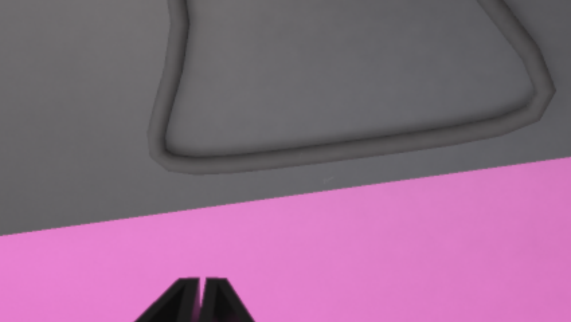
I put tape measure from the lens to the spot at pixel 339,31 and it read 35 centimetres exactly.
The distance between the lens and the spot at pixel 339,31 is 35 centimetres.
